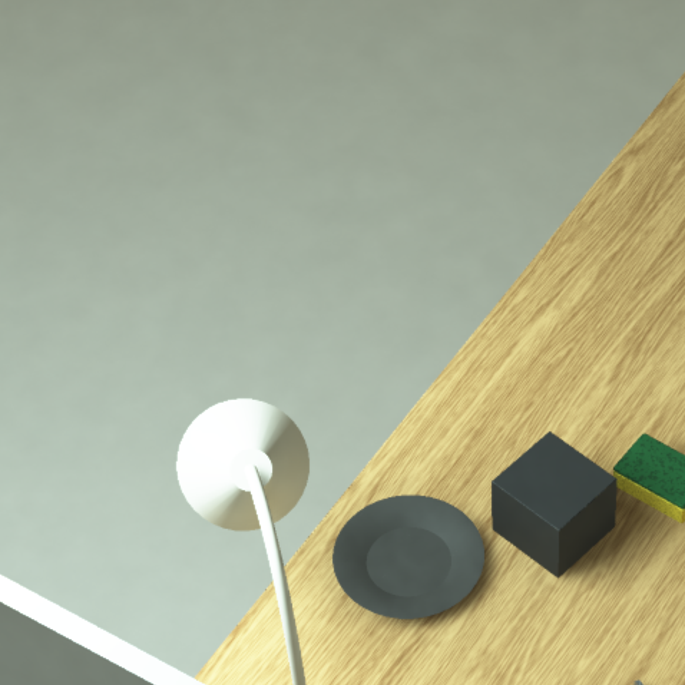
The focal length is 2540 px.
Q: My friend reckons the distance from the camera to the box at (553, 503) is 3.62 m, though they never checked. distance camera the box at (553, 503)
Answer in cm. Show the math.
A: Physical size ≈ 12.5 cm
Edges: (506, 468), (600, 538)
Apparent size = √((600 − 506)² + (538 − 468)²) = 117 px
Depth = focal length × physical size ÷ apparent size = 2540 × 12.5 ÷ 117 = 271.4 cm
